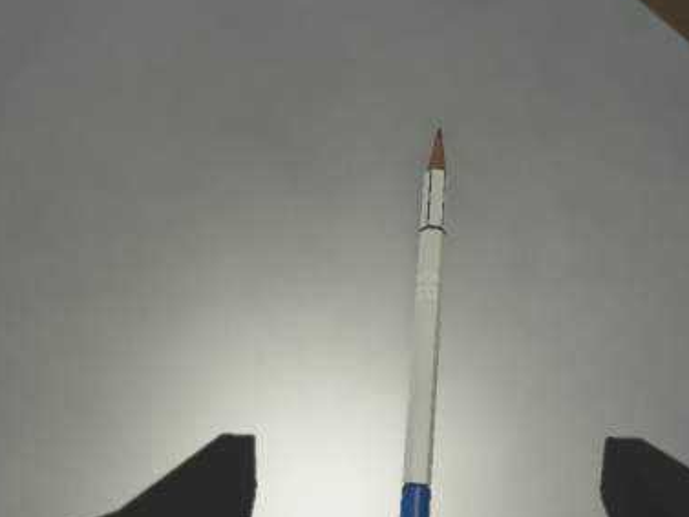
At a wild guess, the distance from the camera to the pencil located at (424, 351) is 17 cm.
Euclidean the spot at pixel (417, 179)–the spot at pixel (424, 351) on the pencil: 6 cm
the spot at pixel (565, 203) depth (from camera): 23 cm
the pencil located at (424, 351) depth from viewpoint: 20 cm
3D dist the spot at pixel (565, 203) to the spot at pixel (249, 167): 10 cm
